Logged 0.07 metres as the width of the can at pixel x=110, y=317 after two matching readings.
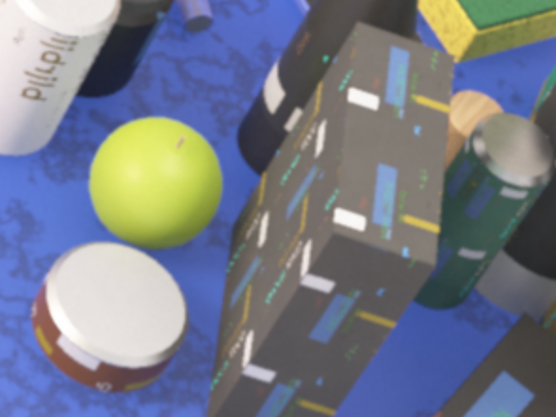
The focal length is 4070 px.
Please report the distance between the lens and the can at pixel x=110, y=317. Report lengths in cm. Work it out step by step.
Actual size = 7.0 cm (from the question)
Edges: (45, 279), (172, 355)
Size in pixels = sqrt((172 - 45)^2 + (355 - 279)^2) = 148 px
Depth = focal length * actual size / size in pixels = 4070 * 7.0 / 148 = 192.5 cm
